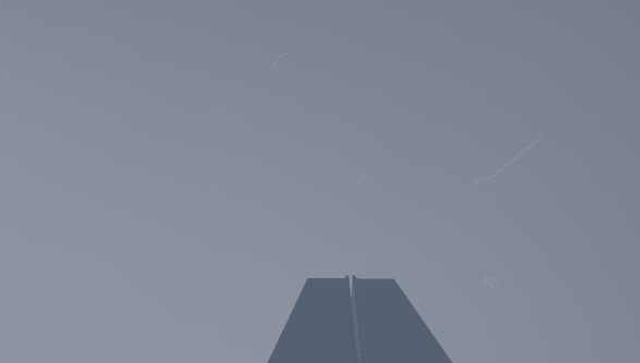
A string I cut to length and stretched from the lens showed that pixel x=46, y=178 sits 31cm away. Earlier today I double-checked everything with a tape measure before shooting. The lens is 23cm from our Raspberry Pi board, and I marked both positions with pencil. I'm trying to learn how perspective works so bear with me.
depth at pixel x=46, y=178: 31cm
